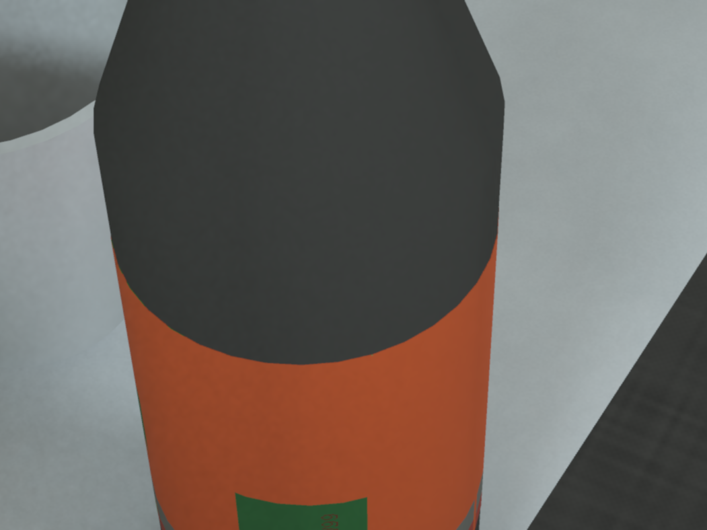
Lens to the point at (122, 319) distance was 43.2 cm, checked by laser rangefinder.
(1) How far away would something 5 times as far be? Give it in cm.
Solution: 216 centimeters
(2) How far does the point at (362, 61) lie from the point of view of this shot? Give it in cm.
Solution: About 24.9 centimeters
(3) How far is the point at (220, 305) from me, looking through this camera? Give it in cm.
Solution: About 27.2 centimeters
